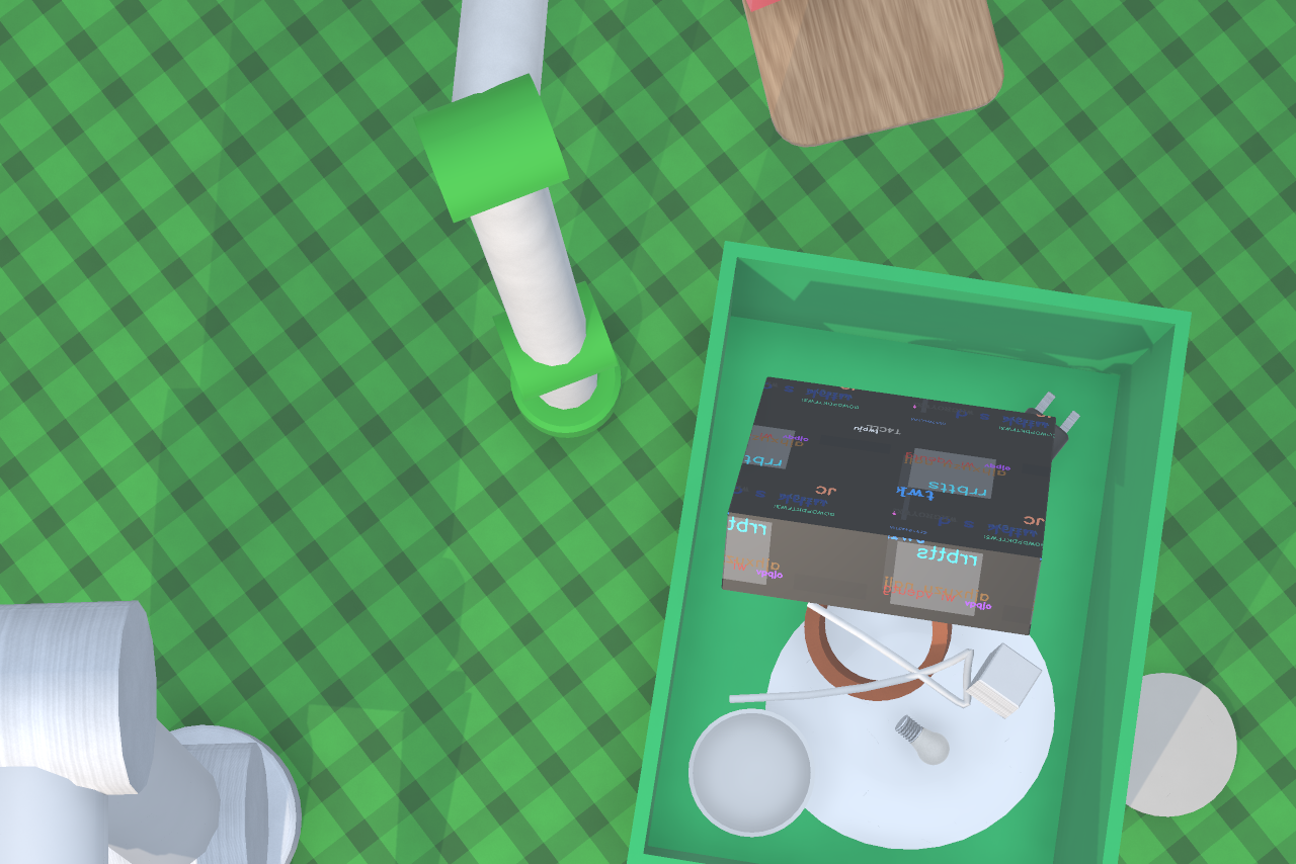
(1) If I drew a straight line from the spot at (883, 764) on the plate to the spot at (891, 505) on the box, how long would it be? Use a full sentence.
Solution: Measured point to point, the spot at (883, 764) on the plate and the spot at (891, 505) on the box are 0.25m apart.
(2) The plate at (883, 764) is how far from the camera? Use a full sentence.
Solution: In camera coordinates, the plate at (883, 764) has a depth of 1.84m.
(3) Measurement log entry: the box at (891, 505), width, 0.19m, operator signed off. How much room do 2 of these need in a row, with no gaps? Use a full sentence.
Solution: It works out to 0.38m.
